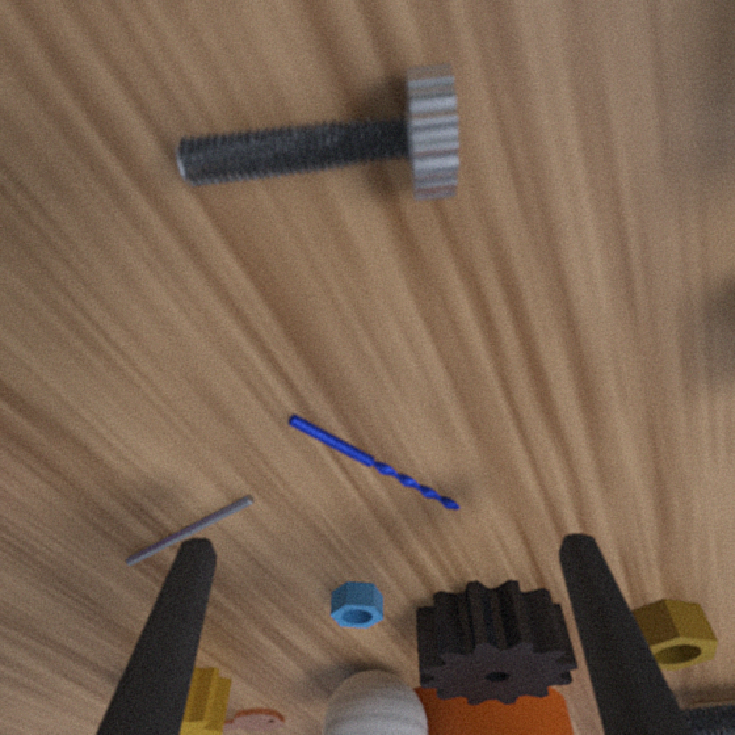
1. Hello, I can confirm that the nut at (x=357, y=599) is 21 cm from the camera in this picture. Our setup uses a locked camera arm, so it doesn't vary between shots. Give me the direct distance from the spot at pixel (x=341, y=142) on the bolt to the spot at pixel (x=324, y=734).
26 cm.
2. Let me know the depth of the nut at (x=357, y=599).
21 cm.
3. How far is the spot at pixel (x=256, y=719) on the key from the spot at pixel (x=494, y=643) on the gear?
18 cm.
